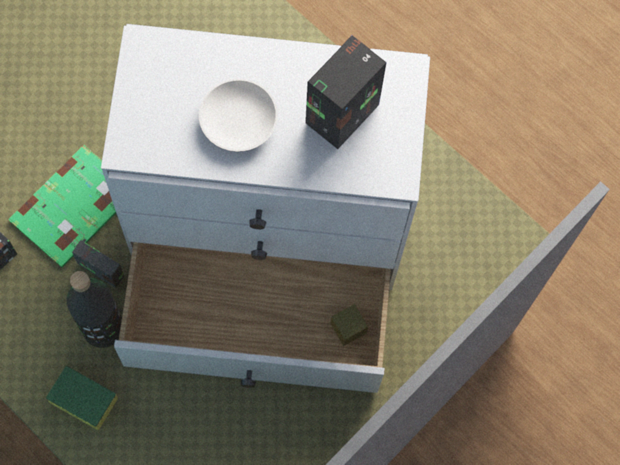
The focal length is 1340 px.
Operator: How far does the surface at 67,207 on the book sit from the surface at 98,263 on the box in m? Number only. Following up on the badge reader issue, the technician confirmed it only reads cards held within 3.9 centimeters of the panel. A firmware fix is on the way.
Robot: 0.16
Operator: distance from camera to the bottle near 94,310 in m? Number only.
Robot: 2.22
